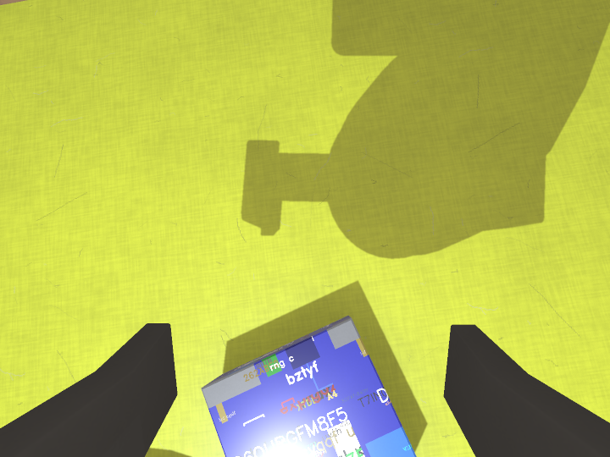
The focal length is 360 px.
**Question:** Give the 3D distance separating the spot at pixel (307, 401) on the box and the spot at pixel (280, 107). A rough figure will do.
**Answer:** Roughly 18 cm.

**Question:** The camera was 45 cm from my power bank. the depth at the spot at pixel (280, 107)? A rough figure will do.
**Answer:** Depth: 24 cm.

